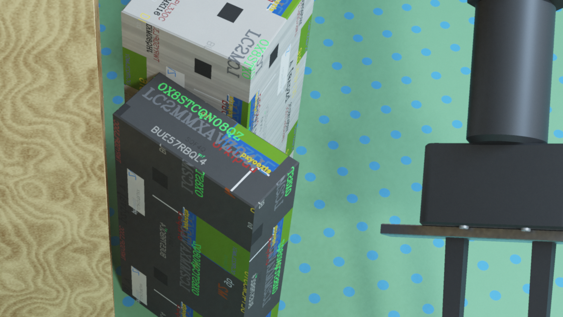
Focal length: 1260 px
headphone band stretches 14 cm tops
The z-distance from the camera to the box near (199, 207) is 66.3 cm.
